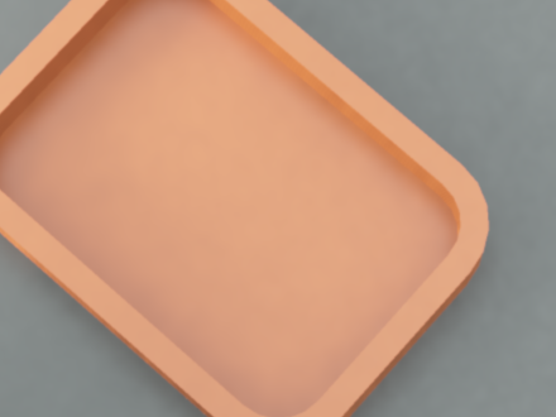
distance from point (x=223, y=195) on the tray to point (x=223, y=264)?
Point (x=223, y=195) on the tray and point (x=223, y=264) are 0.7in apart.

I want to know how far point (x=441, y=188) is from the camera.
Point (x=441, y=188) is at a depth of 22.1in.

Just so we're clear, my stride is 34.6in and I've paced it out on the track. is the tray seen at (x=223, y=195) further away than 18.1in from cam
yes

